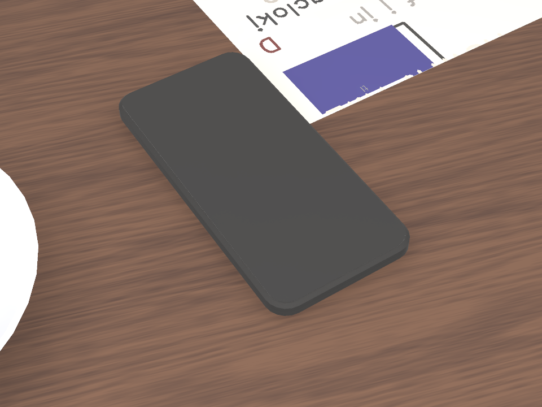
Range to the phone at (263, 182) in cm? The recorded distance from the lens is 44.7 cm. Seen from the camera, the phone at (263, 182) lies at a depth of 44.7 cm.
